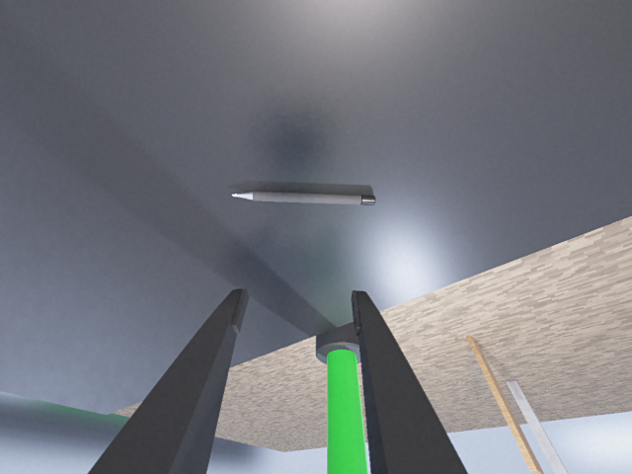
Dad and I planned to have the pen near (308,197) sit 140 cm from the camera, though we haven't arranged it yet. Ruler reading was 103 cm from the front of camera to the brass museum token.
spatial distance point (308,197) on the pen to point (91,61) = 18 cm.
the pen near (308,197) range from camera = 22 cm.
